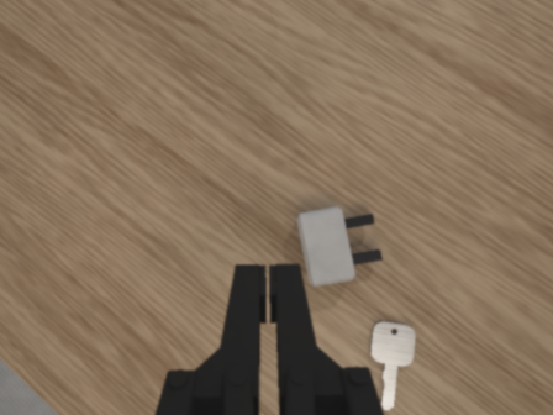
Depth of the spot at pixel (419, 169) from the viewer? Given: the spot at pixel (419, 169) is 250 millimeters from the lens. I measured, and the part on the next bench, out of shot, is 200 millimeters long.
250 millimeters
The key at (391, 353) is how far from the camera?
247 millimeters
